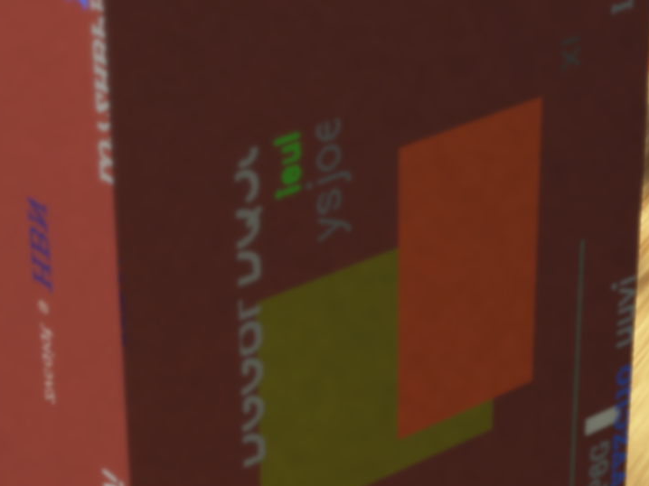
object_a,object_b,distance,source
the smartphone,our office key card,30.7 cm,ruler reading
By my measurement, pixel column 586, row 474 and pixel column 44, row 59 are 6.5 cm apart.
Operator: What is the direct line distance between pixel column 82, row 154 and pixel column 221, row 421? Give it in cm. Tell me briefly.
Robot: 2.4 cm
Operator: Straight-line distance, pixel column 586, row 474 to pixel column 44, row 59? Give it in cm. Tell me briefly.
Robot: Straight line: 6.5 cm.
